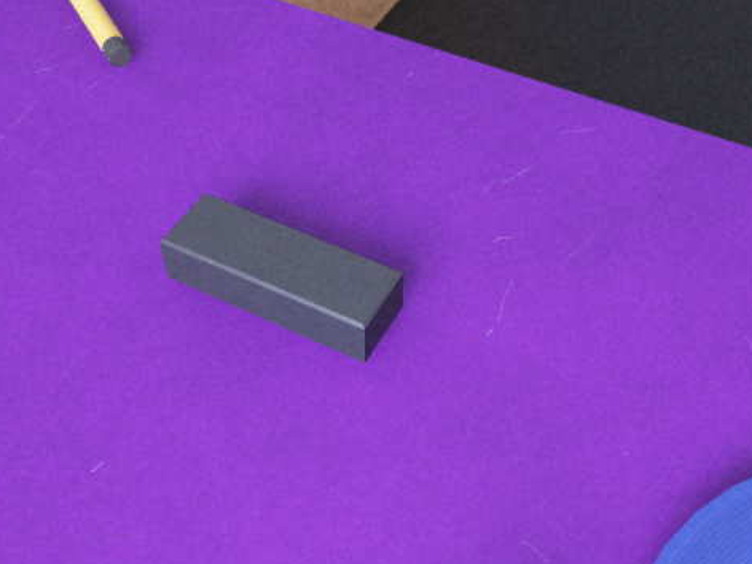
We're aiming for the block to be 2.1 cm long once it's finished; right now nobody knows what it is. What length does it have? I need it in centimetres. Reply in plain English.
I'd say 10.7 cm.

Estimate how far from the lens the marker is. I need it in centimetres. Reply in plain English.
That's 59.1 cm.

